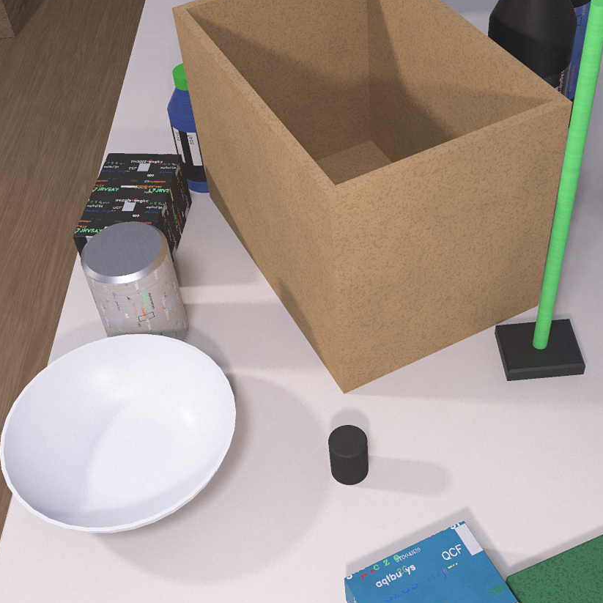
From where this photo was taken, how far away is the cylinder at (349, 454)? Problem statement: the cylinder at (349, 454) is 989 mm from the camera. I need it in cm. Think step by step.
Depth ≈ 98.9 cm (your figure)
Answer: 98.9 cm
